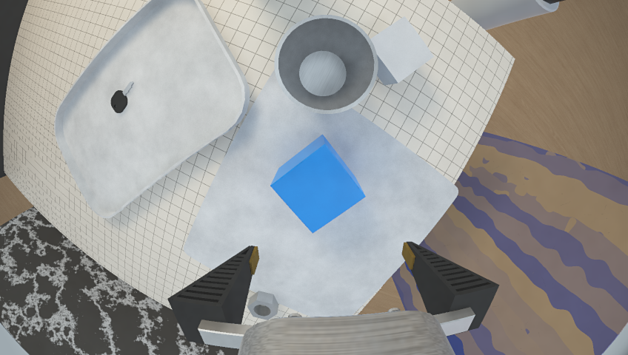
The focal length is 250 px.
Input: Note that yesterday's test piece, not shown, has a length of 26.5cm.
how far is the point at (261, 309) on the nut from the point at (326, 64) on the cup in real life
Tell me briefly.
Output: 34.1cm or so.
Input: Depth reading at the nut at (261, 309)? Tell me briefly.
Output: 34cm from the camera.
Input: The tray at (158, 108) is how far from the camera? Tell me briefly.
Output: Approximately 25.7cm.
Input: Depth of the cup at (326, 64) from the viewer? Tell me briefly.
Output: About 24.5cm from the camera.
